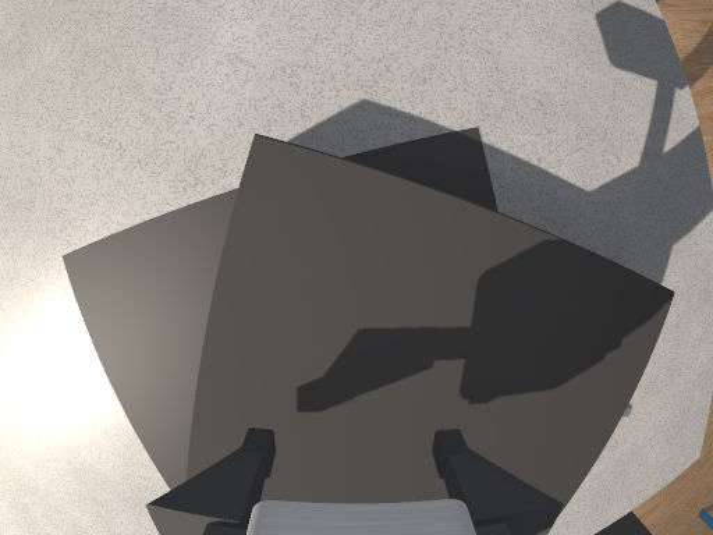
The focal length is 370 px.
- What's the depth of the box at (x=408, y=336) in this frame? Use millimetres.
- 147 millimeters
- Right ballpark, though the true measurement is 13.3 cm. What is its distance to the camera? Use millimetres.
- 133 millimeters
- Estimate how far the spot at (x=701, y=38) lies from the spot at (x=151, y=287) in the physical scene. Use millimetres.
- 1686 millimeters
